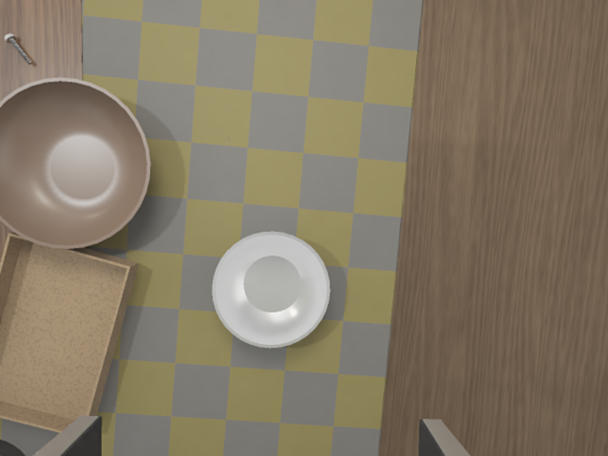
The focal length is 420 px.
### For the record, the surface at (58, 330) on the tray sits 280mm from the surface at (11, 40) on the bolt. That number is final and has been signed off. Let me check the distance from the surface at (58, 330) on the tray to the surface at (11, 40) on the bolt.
280mm

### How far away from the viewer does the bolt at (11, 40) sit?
approximately 393mm

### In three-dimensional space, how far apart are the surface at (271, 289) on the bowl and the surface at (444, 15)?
approximately 1029mm

